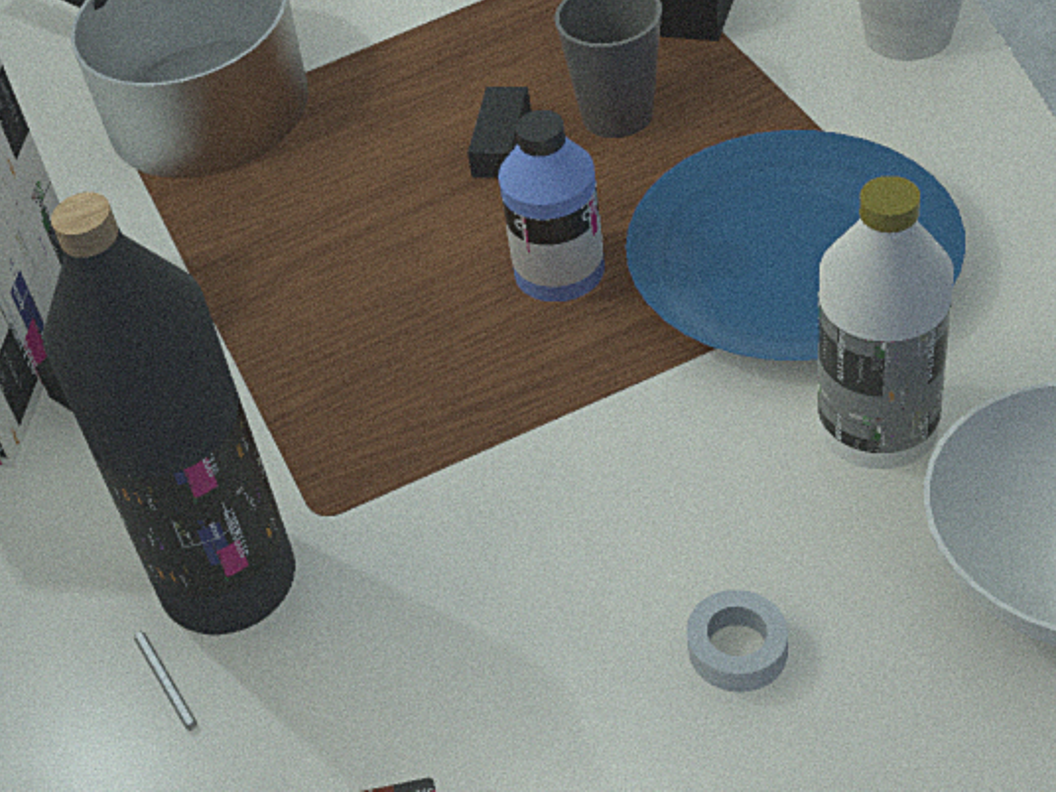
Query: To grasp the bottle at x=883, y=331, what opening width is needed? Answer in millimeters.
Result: That'd be about 68 millimetres.
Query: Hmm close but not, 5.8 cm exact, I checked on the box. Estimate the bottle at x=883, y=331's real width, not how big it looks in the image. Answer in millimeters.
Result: 58 millimetres wide.
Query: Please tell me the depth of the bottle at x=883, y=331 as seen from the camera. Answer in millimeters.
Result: Depth: 809 millimetres.
